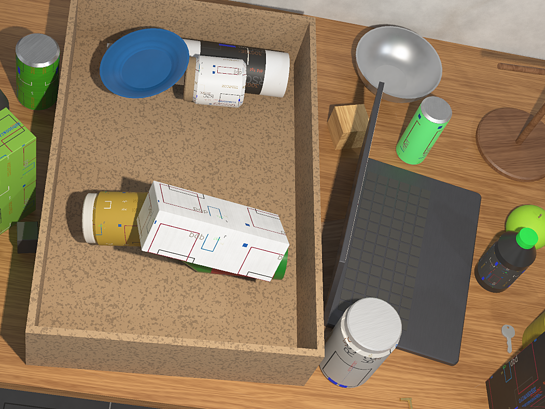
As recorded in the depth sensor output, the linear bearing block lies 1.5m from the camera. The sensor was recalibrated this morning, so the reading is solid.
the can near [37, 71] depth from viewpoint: 1.5m
